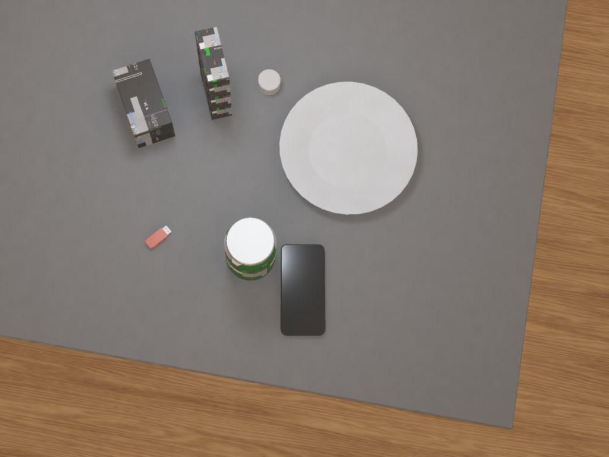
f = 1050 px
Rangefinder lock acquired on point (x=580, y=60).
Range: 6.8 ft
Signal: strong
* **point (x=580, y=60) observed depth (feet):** 6.8
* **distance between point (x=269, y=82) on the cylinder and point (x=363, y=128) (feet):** 0.5
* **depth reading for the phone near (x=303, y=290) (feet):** 4.7
